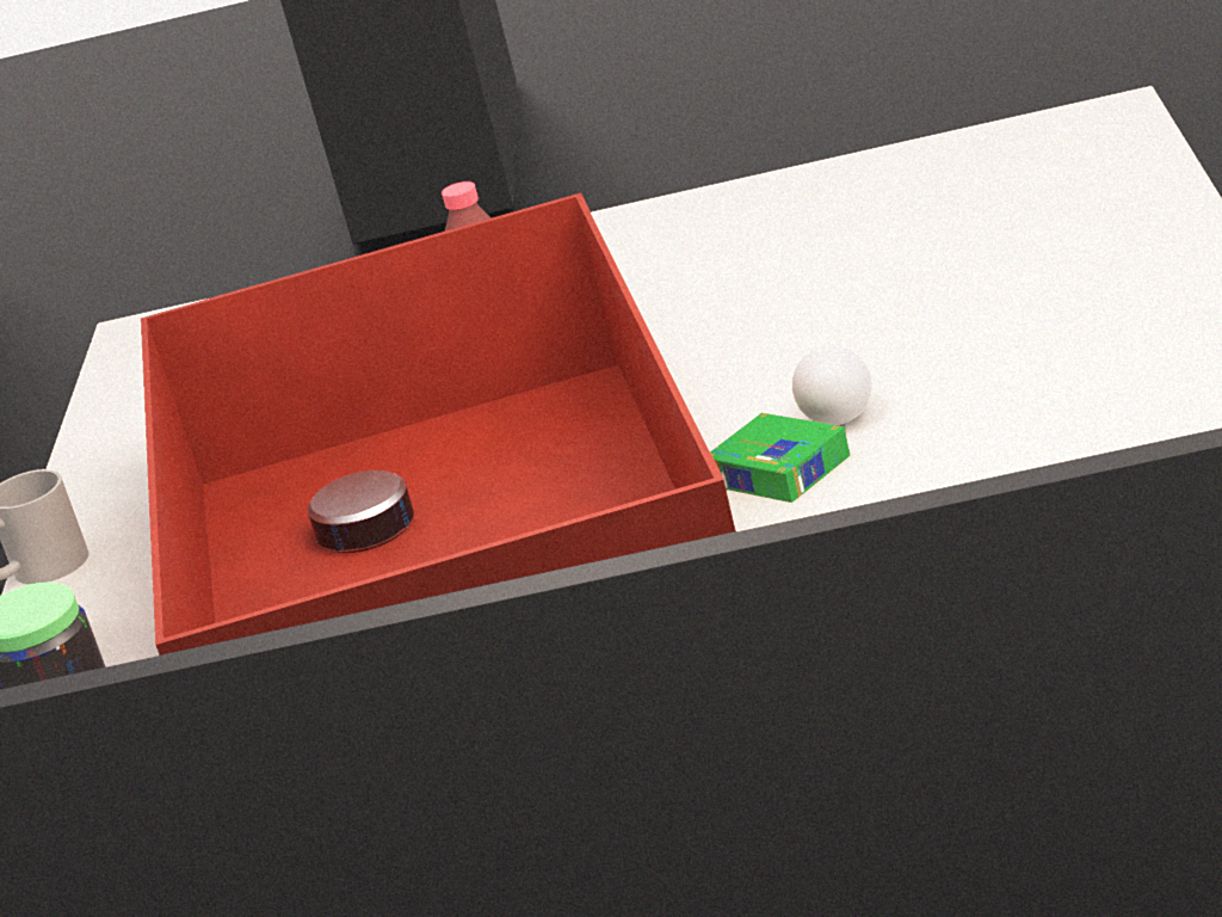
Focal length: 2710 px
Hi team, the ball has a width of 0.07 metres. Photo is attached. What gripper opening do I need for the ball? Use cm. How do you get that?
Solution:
Actual size ~ 7.0 cm (your figure)
So the width is 7.0 cm.
